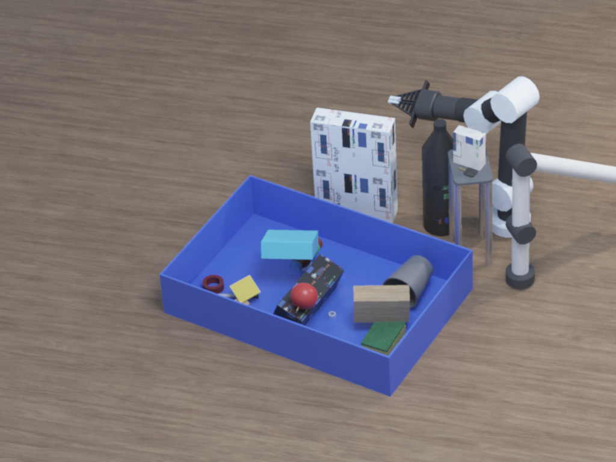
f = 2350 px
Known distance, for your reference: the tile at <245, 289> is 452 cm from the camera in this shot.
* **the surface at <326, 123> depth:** 457 cm
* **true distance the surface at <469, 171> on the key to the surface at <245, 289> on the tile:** 49 cm
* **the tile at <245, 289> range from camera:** 452 cm
